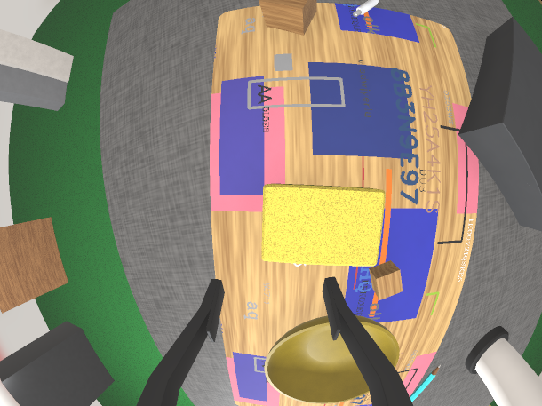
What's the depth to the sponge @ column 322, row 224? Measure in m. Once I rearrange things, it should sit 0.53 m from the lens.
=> I'd say 0.149 m.
